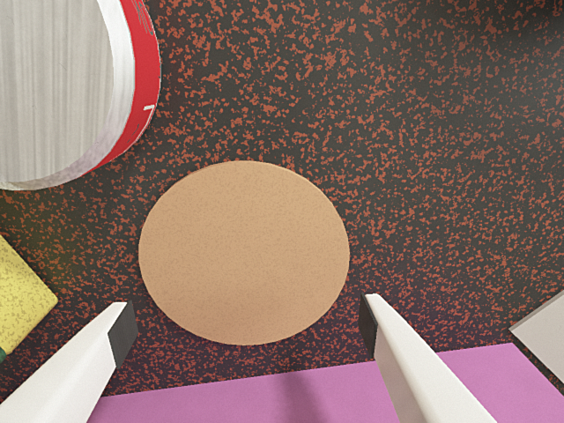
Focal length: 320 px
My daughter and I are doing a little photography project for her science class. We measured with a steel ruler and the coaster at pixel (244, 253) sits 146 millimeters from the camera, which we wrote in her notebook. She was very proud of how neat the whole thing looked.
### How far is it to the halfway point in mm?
Going by the figure you gave, it's 73 millimeters.

